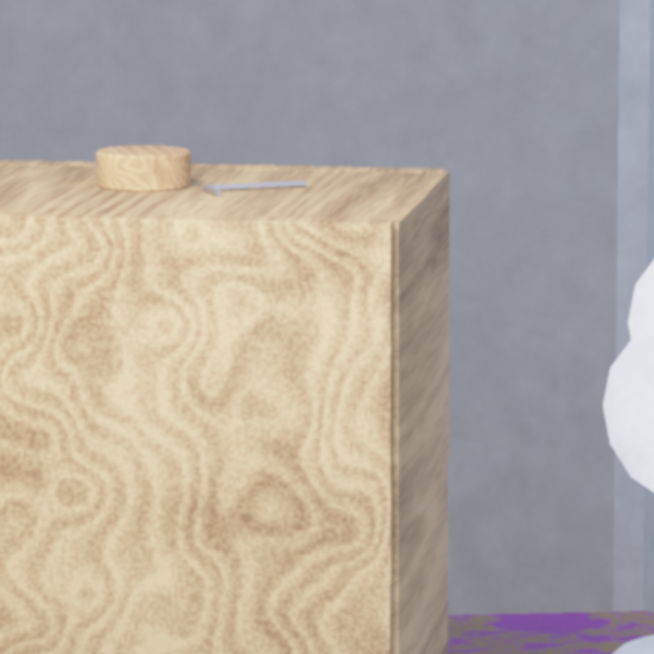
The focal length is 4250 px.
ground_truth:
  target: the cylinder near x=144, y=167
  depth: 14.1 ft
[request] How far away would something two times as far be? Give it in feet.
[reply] Going by the figure you gave, it's 28.2 ft.
